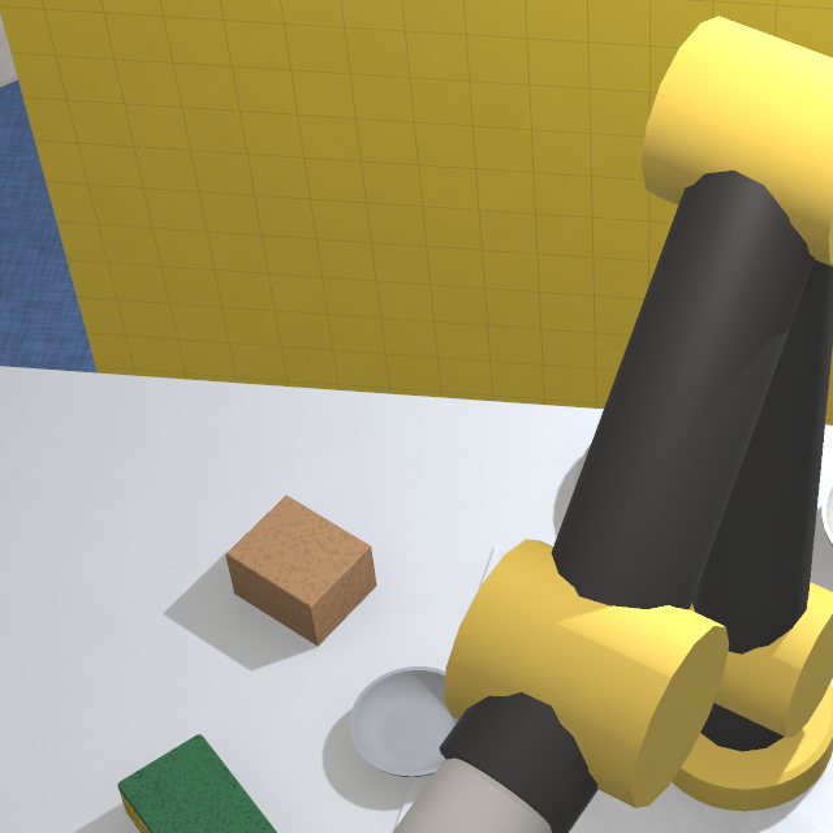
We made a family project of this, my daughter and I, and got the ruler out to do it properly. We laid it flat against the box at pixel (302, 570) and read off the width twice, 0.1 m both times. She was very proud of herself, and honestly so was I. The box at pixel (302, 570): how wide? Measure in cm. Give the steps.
Real span ≈ 10.0 cm (as stated)
No estimate is needed, so the answer is 10.0 cm.
